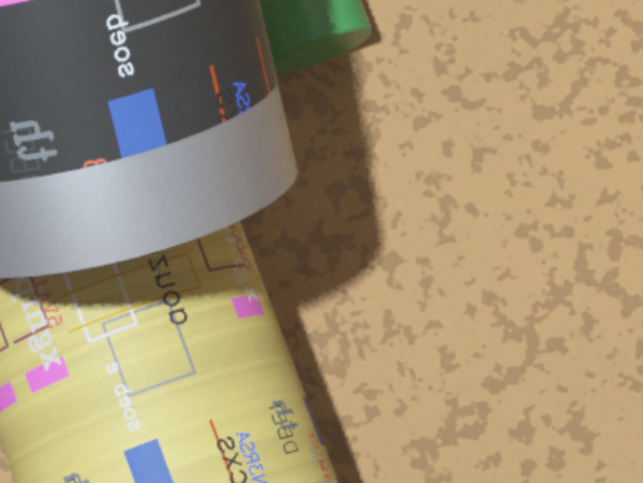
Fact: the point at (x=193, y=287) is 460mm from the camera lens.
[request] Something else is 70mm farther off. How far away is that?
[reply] 530mm.
